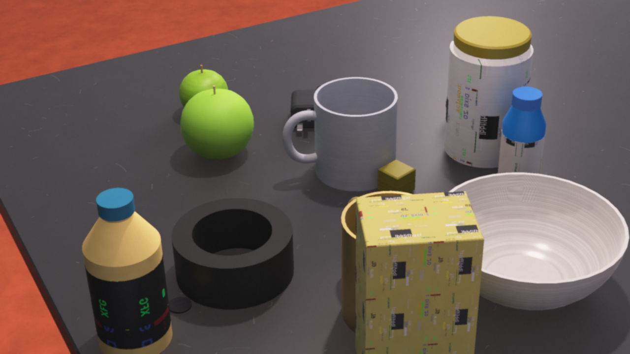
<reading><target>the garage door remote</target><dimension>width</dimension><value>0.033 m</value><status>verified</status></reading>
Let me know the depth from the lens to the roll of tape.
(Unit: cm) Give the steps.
Real span ≈ 11.1 cm
Edge pixels: (174, 259), (293, 247)
Span in pixels = √((293 - 174)² + (259 - 247)²) = 120 px
Focal length ≈ 1010 px
Depth = focal length × real span / span in pixels = 1010 × 11.1 / 120 = 93.4 cm
